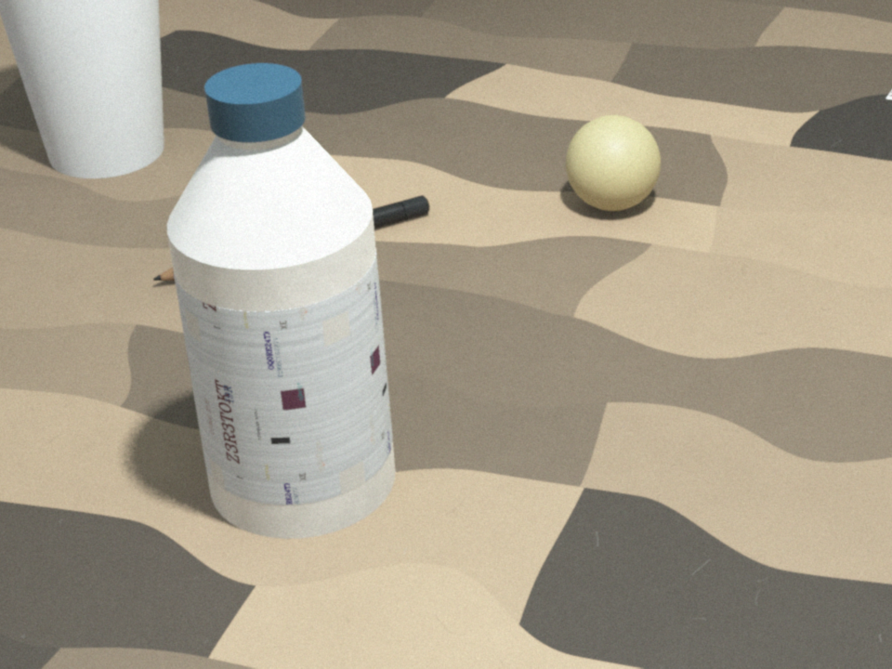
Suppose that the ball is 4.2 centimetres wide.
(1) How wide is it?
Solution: 4.2 centimetres.
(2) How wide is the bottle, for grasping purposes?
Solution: Around 6.6 centimetres.
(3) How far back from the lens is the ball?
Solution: Around 74.3 centimetres.
